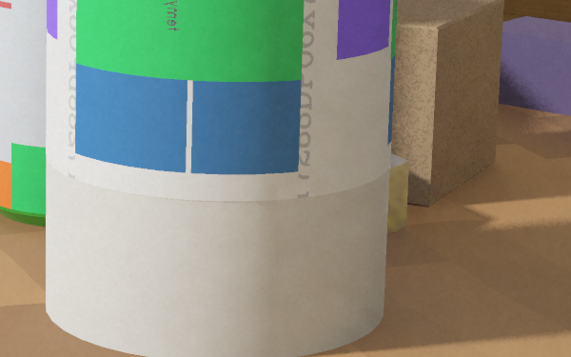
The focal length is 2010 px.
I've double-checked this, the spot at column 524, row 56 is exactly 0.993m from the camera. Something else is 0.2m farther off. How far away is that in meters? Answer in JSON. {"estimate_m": 1.193}
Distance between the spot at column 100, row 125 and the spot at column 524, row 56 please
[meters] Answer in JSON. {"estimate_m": 0.411}
